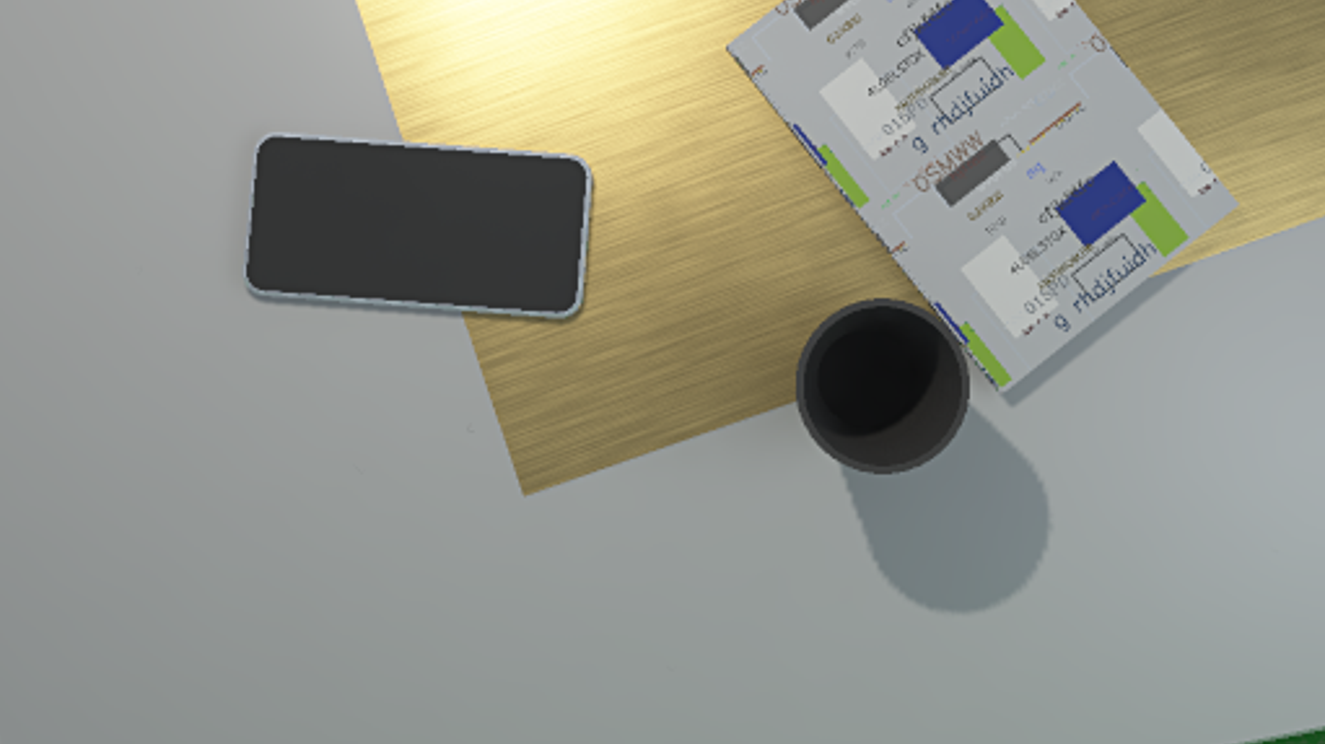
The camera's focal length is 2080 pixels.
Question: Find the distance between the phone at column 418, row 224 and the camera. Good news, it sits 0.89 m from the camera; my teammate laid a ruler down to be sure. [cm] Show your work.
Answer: Distance = 89.0 cm (your figure)
Answer: 89.0 cm
